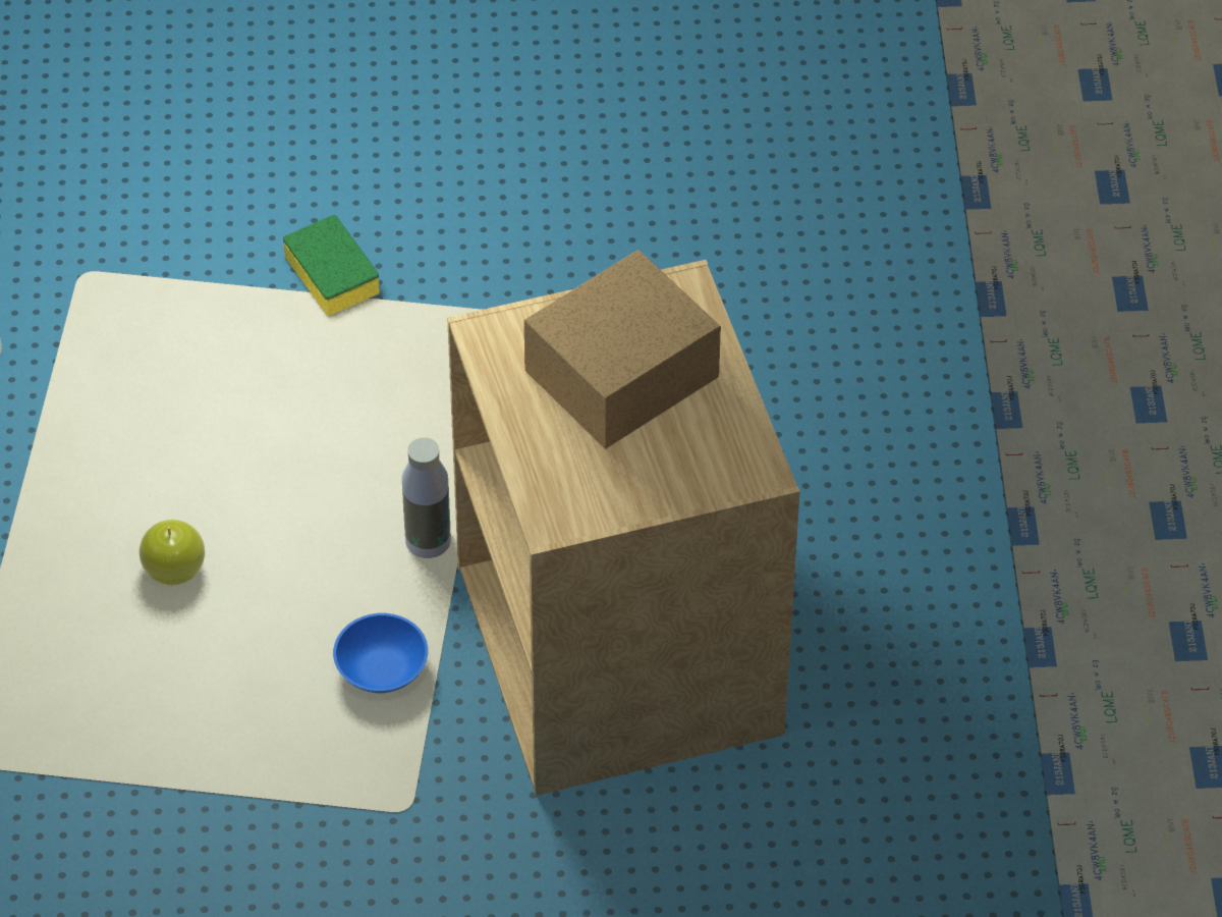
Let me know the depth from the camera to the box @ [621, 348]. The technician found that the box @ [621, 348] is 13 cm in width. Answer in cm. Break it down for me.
Actual size ≈ 13.0 cm, as given
Edges: (549, 394), (694, 302)
Size in pixels = sqrt((694 - 549)^2 + (394 - 302)^2) = 172 px
Focal length ≈ 4240 px
Distance = focal length * actual size / size in pixels = 4240 * 13.0 / 172 = 320.5 cm
